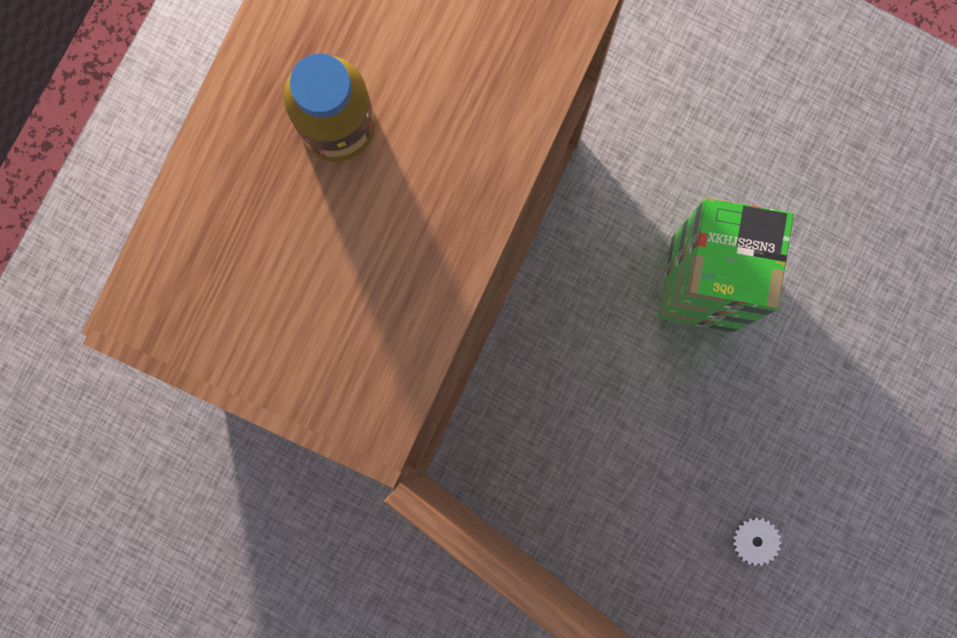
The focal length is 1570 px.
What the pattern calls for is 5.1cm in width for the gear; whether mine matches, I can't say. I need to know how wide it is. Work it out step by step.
Depth: about 131.2 cm
Edge pixels: (733, 541), (779, 541)
Span in the image = 779 - 733 = 46 px
True span = depth * span in the image / focal length = 131.2 * 46 / 1570 = 3.8 cm
